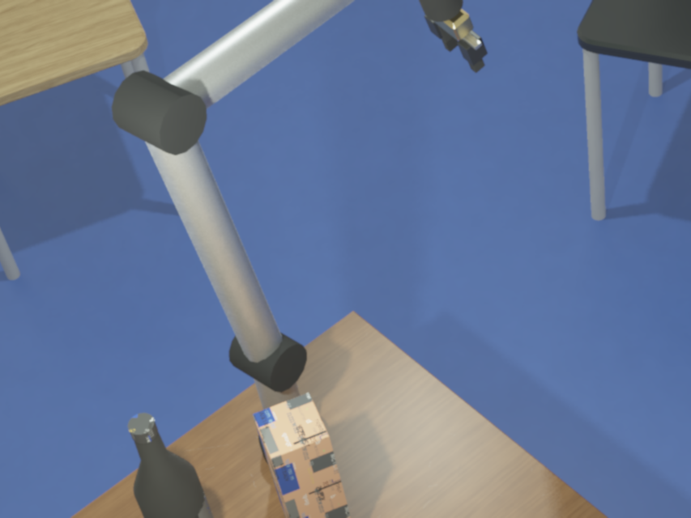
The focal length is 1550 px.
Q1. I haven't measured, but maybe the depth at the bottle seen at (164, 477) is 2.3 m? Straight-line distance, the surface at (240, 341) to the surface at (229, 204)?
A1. ~1.4 m

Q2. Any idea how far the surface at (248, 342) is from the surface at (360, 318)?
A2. ~0.4 m

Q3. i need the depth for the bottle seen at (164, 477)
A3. ~1.8 m

